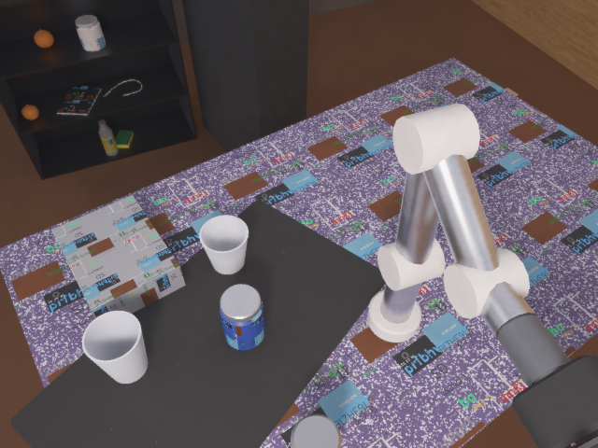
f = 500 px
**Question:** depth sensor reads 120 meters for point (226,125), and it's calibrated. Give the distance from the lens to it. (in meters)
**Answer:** That 120 meters doesn't fit this picture. I'd estimate 2.23 meters.

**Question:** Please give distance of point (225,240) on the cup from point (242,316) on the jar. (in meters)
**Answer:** 0.24 meters

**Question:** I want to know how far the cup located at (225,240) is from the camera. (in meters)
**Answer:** It's 0.97 meters away.

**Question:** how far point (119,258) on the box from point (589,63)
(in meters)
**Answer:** Close to 2.86 meters.

